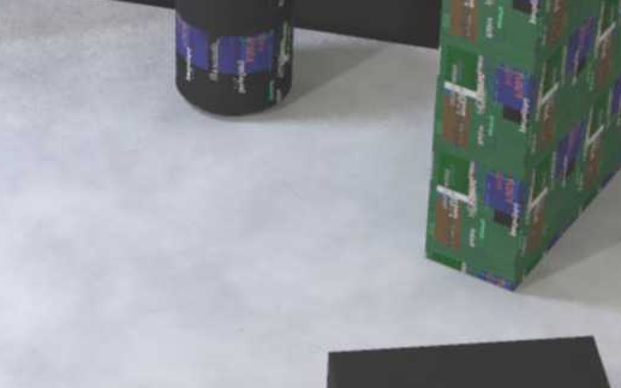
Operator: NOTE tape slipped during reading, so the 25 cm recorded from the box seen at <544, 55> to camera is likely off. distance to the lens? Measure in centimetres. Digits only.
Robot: 152
